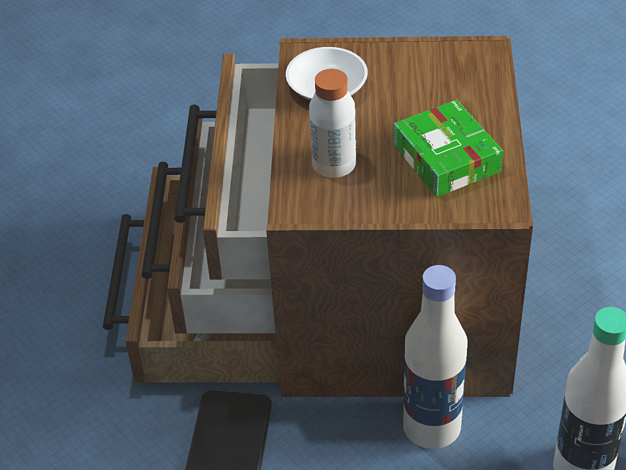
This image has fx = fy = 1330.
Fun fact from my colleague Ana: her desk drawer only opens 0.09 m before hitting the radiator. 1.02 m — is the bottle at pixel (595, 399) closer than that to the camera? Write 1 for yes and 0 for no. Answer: 0
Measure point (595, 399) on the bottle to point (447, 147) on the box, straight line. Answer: 0.27 m
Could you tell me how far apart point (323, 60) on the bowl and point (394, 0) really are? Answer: 0.53 m
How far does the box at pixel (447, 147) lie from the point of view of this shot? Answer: 1.26 m
